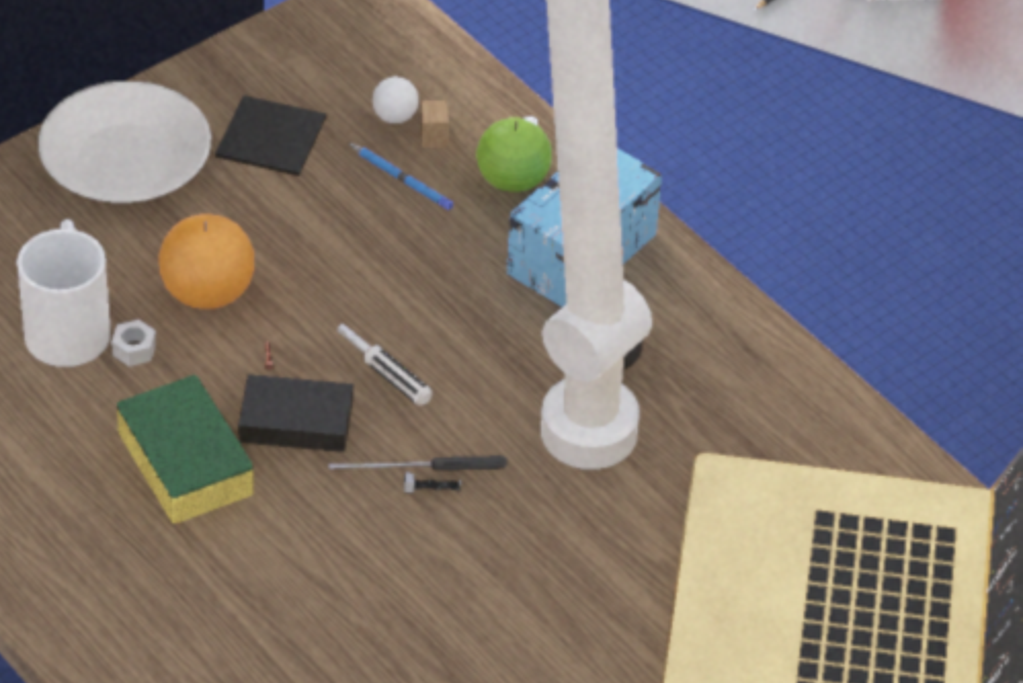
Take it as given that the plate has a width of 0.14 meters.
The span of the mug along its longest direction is 0.11 meters.
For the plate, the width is 0.14 meters.
